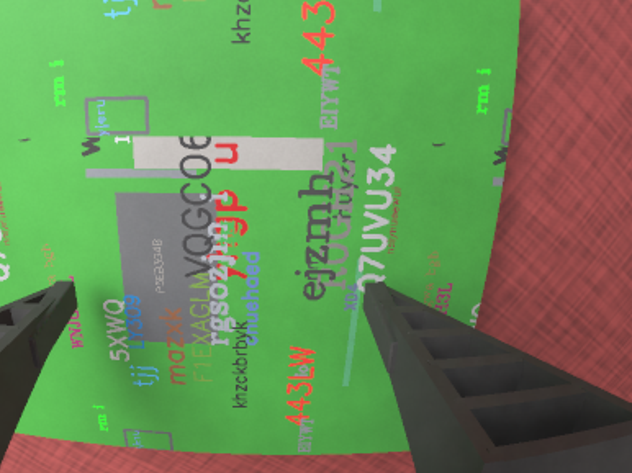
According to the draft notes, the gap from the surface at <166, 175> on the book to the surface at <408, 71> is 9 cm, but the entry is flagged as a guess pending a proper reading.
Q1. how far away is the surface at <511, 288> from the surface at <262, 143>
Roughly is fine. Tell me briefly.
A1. Around 11 cm.

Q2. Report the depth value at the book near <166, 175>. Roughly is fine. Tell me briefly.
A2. Approximately 14 cm.

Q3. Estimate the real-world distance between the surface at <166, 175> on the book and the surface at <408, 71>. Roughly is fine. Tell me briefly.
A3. 7 cm

